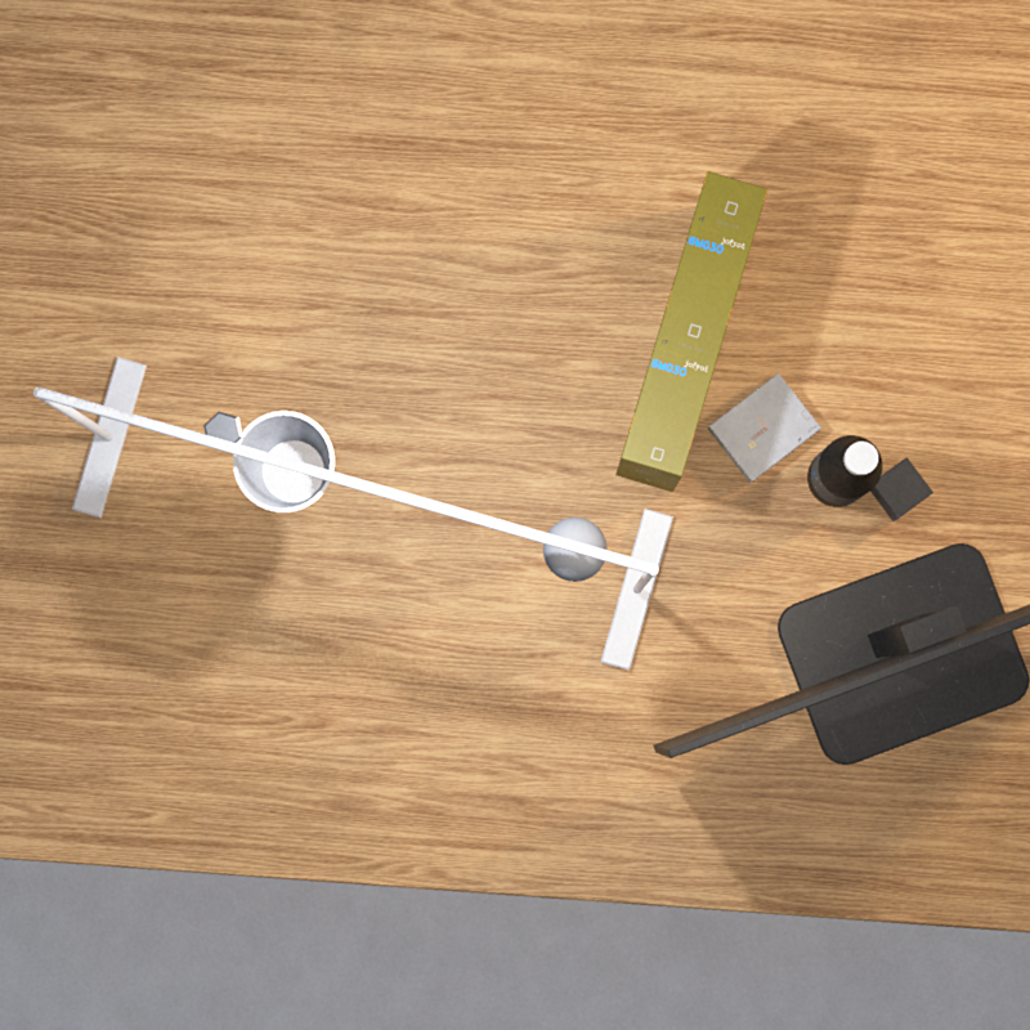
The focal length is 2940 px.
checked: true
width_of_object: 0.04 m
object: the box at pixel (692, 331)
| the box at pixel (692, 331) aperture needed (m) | 0.04 |
